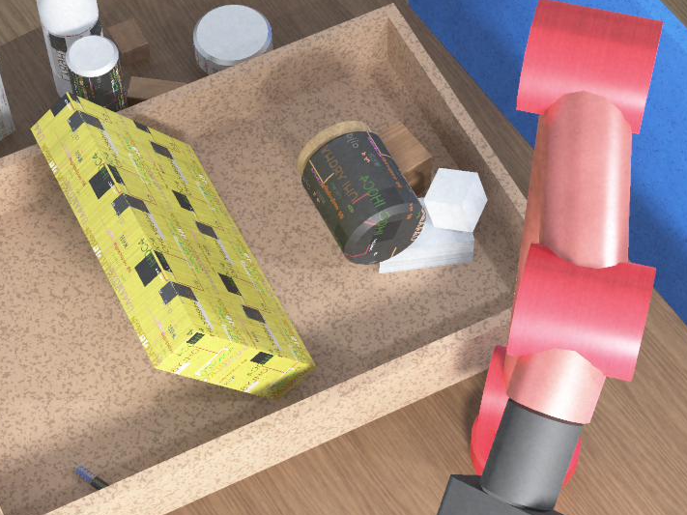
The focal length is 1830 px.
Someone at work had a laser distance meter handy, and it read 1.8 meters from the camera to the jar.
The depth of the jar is 1.8 meters.
